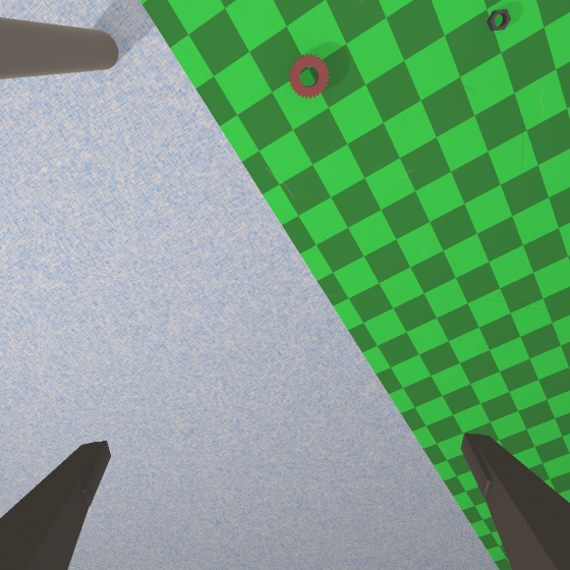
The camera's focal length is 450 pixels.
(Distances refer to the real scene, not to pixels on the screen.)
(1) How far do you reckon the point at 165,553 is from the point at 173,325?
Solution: 50.3 inches
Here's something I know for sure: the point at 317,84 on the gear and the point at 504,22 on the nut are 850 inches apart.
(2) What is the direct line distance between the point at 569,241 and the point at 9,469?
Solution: 84.3 inches
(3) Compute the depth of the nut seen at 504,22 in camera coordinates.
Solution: 12.6 inches
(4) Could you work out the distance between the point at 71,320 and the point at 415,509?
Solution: 63.9 inches
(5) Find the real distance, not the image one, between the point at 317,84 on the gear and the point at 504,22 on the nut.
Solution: Roughly 5.5 inches. The 850 inches figure must have the wrong number or unit.
